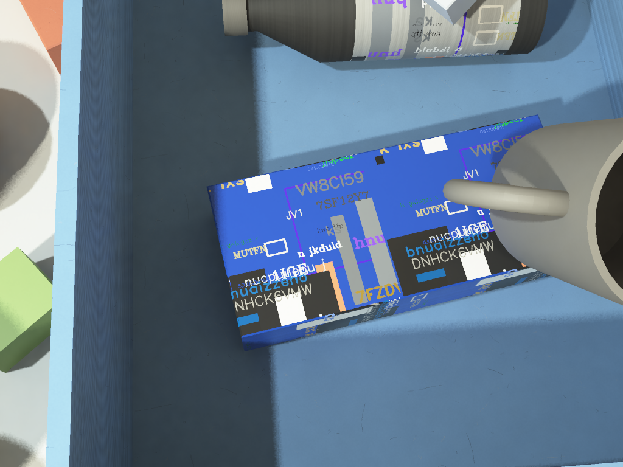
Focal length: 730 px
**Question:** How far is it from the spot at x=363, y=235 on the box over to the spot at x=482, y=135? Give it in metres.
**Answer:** Straight line: 0.086 meters.

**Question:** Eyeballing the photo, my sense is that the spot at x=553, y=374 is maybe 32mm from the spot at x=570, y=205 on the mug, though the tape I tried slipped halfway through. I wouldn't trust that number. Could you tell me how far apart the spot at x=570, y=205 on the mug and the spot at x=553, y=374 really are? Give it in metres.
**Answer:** approx 0.15 meters

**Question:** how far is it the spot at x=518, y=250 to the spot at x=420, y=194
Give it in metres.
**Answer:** Approximately 0.06 meters.

